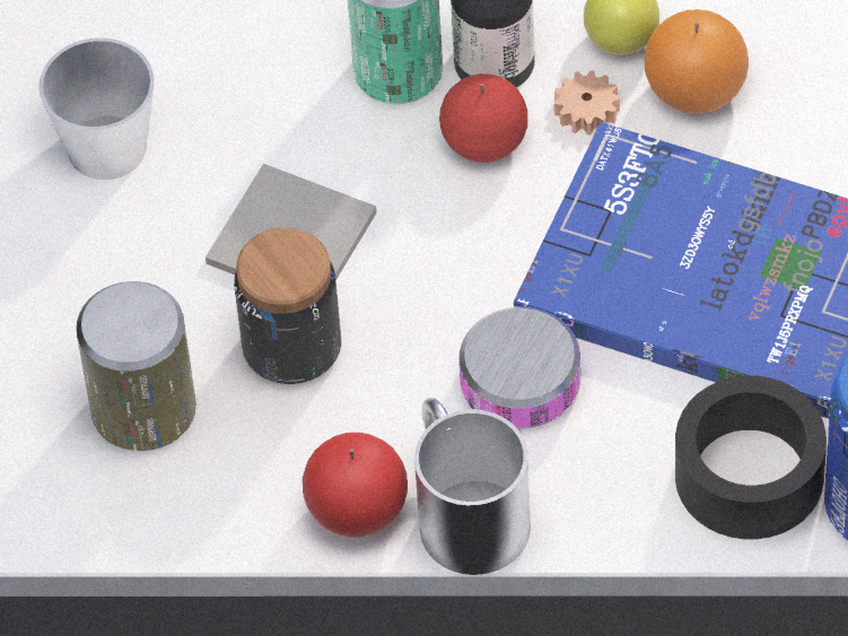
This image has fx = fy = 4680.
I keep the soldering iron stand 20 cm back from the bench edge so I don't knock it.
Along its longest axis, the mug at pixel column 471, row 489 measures 12 cm.
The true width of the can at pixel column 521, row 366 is 8 cm.
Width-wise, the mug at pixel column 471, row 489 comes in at 7 cm.
